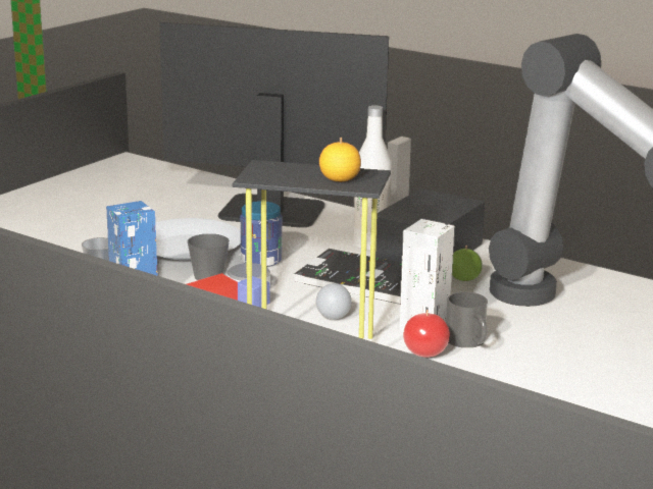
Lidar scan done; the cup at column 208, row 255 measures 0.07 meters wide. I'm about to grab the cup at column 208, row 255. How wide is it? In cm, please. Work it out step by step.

Physical size ~ 7.0 cm (from the question)
There's nothing to calculate: the width is 7.0 cm.
